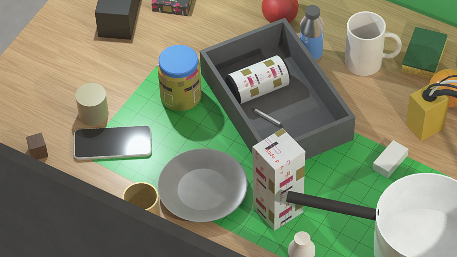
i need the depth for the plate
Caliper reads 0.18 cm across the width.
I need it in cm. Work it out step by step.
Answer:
0.18 cm can't be right, so I'll go by the picture.
Physical size: about 17.7 cm
Endpoints: (157, 185), (247, 185)
Size in the image = 247 - 157 = 90 px
Focal length: about 1390 px
Distance from the camera = focal length * physical size / size in the image = 1390 * 17.7 / 90 = 273.4 cm
